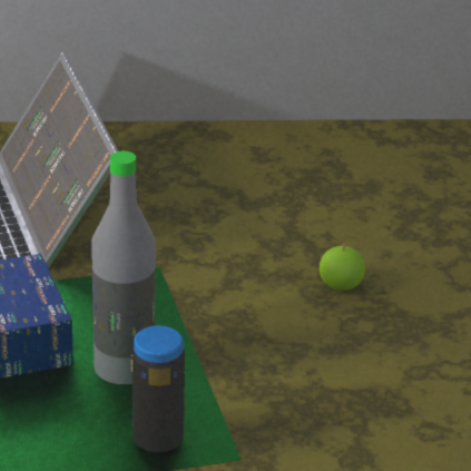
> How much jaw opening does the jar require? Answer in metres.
0.06 m
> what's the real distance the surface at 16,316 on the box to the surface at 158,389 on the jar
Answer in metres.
0.25 m
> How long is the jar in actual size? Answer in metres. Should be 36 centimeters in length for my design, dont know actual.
0.15 m
